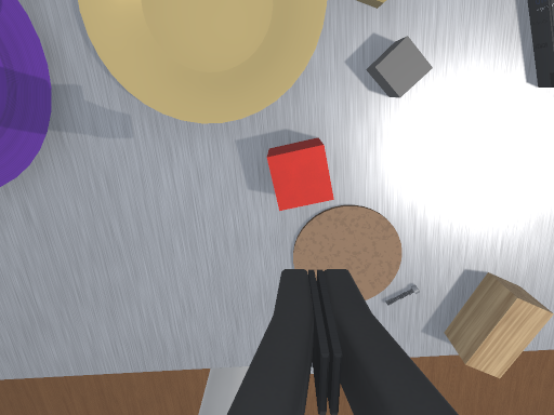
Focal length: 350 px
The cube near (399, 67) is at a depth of 24 cm.
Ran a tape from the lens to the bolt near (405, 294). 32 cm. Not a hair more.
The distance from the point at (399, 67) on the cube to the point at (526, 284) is 24 cm.
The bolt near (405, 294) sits 32 cm from the camera.
